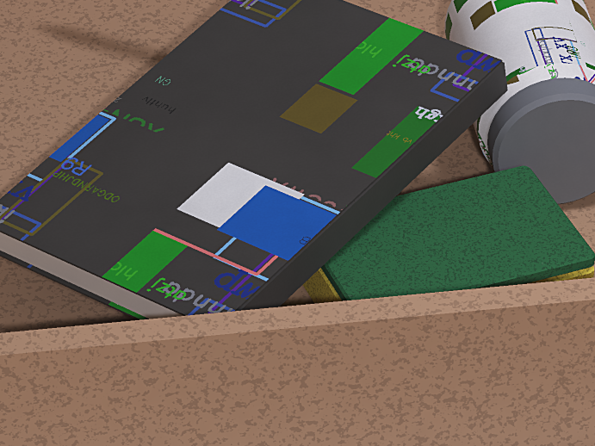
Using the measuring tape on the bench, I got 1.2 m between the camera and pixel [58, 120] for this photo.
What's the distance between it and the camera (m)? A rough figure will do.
1.2

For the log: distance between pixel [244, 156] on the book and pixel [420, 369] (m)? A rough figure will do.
0.1

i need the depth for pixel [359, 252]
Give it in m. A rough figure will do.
1.1

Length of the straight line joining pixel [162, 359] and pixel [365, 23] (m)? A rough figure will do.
0.2

